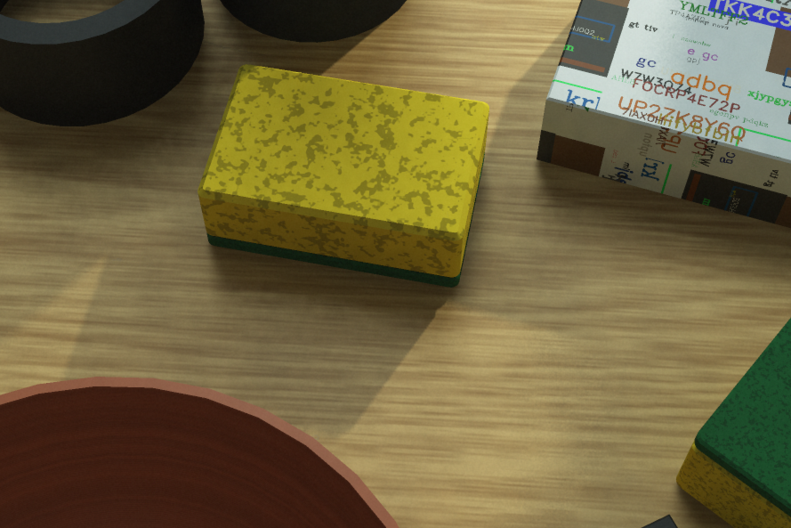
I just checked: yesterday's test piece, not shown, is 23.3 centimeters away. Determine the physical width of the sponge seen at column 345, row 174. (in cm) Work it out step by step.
Depth ~ 47.1 cm
Edge pixels: (325, 264), (357, 82)
Apparent size = sqrt((357 - 325)**2 + (264 - 82)**2) = 185 px
Focal length ~ 1320 px
Real size = depth * apparent size / focal length = 47.1 * 185 / 1320 = 6.6 cm
